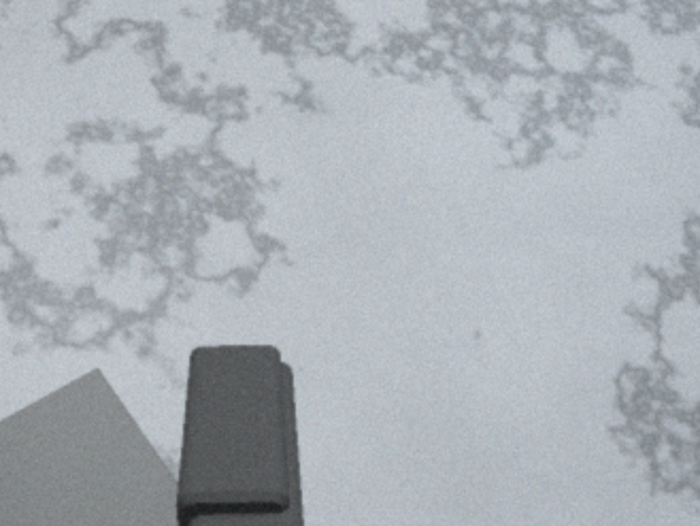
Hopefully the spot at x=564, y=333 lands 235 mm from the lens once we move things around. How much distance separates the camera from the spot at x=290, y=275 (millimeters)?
281
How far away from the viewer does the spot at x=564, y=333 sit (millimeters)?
289
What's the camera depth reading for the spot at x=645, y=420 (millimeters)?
279
